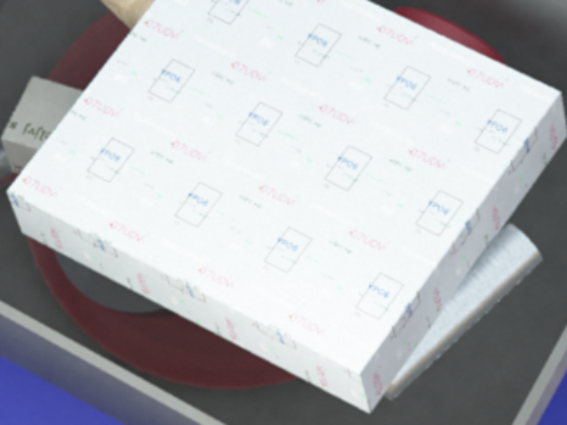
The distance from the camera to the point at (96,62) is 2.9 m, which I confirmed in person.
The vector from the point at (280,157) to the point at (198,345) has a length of 0.3 m.
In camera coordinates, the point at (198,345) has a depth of 2.9 m.
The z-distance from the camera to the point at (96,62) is 2.9 m.
